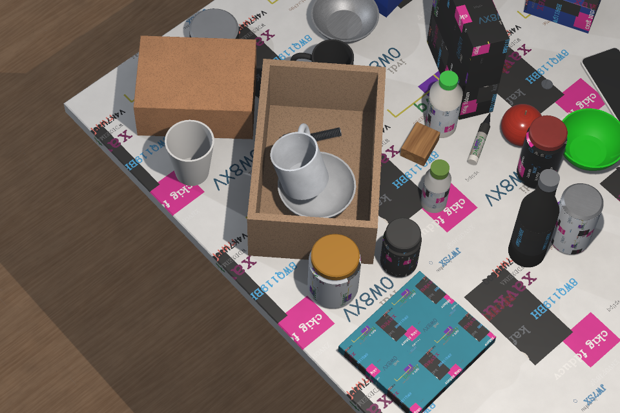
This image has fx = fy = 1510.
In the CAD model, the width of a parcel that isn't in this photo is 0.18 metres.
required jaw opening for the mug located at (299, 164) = 0.07 metres
